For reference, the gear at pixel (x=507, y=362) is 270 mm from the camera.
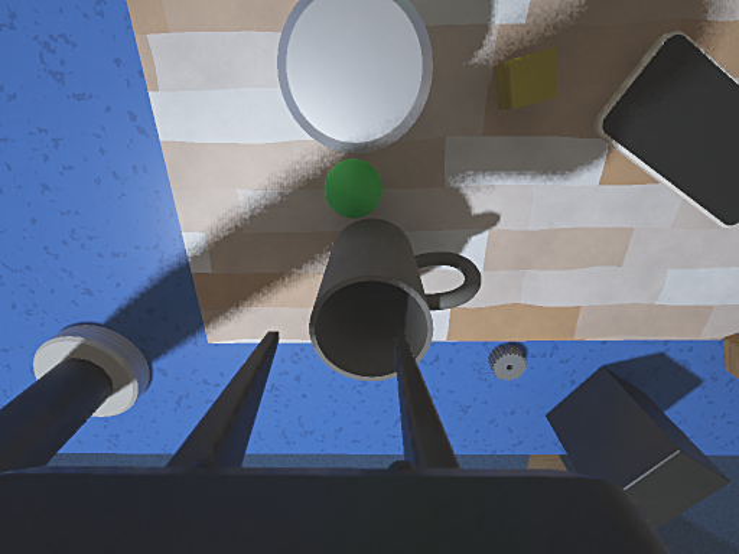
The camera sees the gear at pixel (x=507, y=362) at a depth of 270 mm.
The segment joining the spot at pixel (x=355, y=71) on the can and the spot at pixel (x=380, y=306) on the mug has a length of 157 mm.
